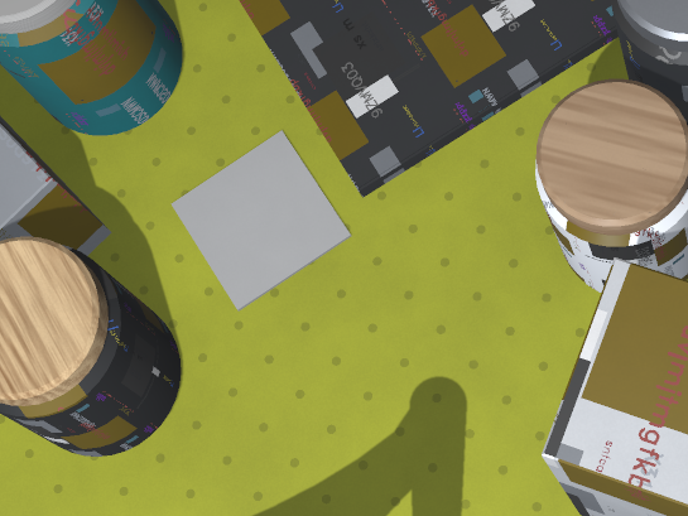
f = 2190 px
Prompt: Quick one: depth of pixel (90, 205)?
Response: 932 mm

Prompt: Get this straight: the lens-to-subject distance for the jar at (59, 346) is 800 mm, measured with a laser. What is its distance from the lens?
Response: 800 mm

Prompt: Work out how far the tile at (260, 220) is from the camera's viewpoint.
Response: 911 mm

